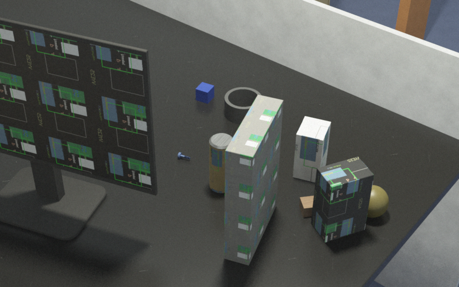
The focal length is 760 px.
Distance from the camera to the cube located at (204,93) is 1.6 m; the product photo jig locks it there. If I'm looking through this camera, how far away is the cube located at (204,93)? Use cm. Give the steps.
Distance: about 160.0 cm (your figure)
Answer: 160.0 cm
